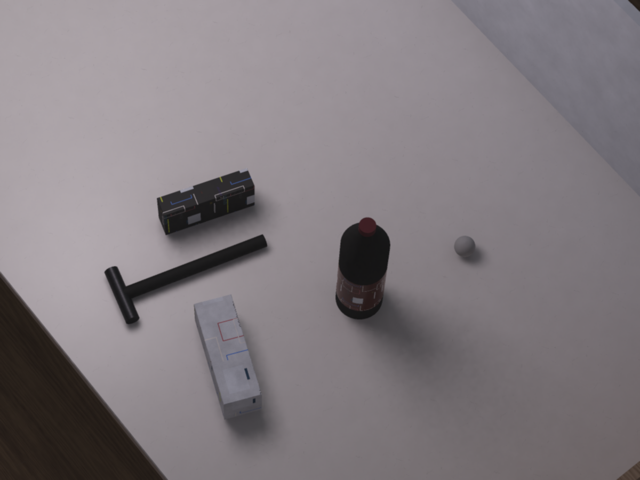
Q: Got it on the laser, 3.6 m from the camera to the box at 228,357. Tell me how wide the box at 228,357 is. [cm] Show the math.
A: Depth = 360.0 cm (your figure)
Edge pixels: (207, 362), (248, 350)
Size in pixels = √((248 − 207)² + (362 − 350)²) = 43 px
Focal length ≈ 2010 px
True size = depth × size in pixels ÷ focal length = 360.0 × 43 ÷ 2010 = 7.7 cm
